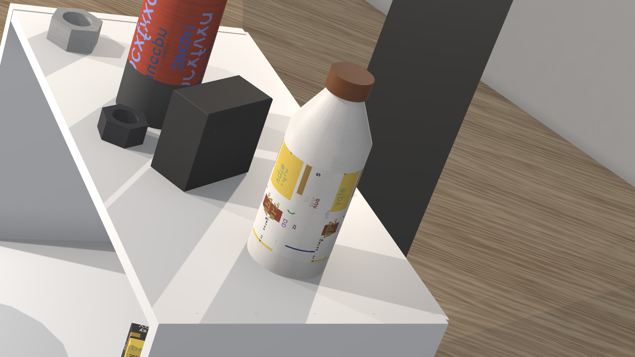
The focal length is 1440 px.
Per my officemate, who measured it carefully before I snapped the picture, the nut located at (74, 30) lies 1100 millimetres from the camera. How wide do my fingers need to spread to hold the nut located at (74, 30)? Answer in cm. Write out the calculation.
Distance from the camera = 110.0 cm, as given
Opposite edges: (49, 23), (98, 36)
Span in the image = √((98 − 49)² + (36 − 23)²) = 51 px
Real span = distance from the camera × span in the image ÷ focal length = 110.0 × 51 ÷ 1440 = 3.9 cm
